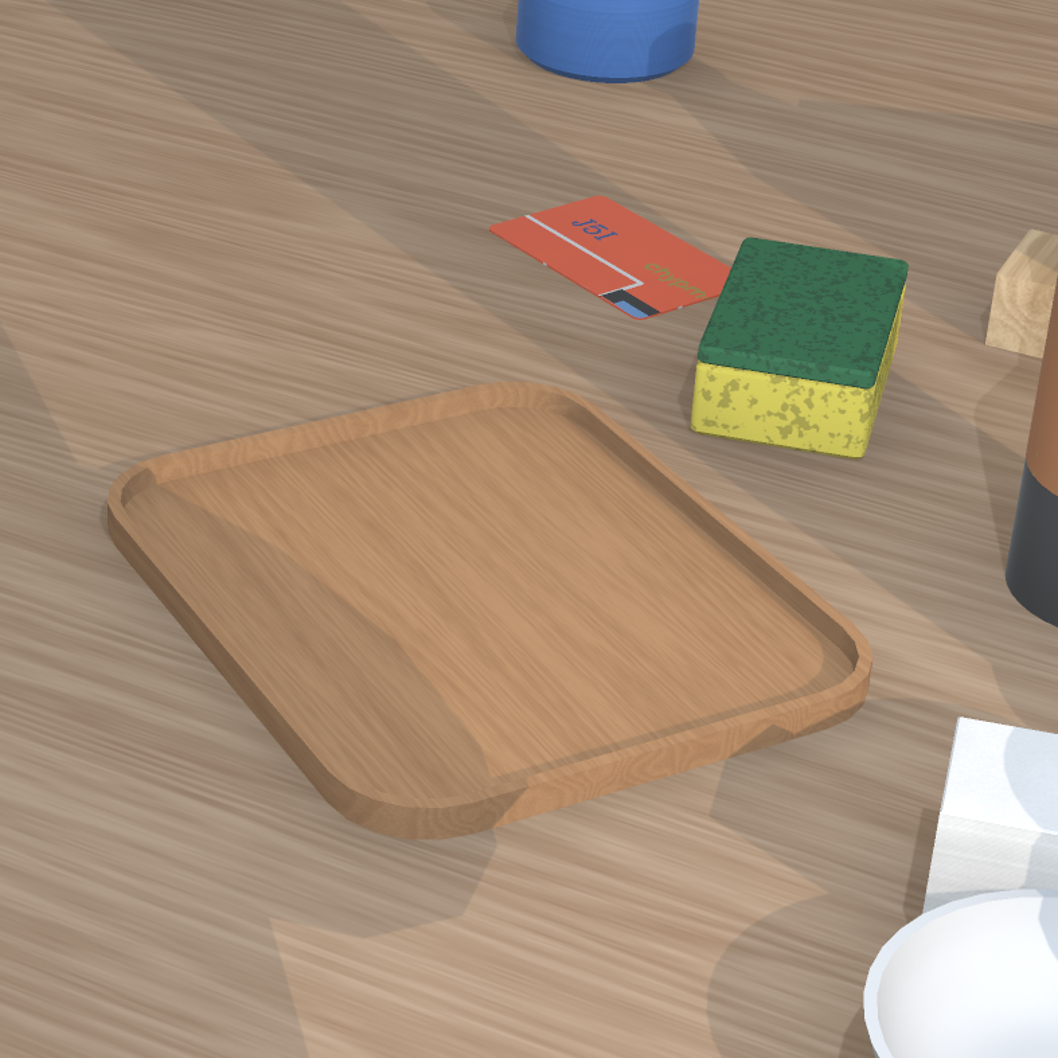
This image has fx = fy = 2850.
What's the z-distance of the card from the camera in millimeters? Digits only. 1010
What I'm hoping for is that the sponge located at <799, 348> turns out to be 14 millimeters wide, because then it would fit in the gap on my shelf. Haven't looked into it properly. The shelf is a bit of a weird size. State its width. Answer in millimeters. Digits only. 60
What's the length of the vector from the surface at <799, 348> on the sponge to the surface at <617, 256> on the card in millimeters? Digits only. 139
